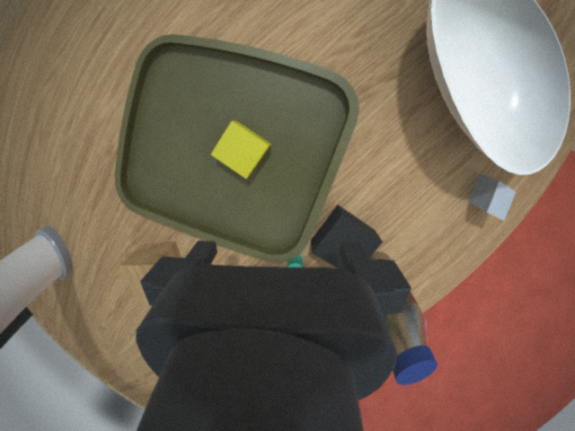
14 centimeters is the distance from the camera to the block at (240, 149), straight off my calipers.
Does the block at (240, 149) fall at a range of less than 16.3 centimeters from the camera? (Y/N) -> Y.
